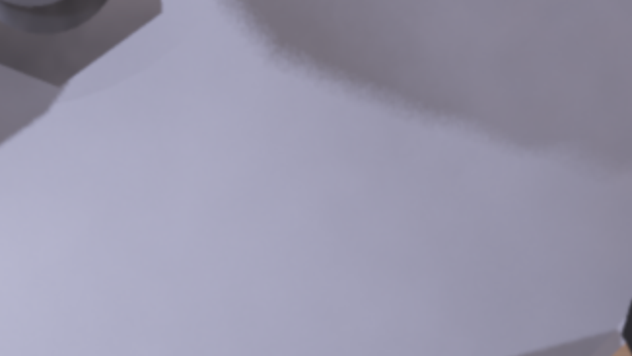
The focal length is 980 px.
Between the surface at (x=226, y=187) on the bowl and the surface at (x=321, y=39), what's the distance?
roughly 29 millimetres
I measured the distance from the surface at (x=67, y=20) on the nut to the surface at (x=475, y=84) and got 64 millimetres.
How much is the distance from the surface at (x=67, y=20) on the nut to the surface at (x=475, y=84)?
64 millimetres
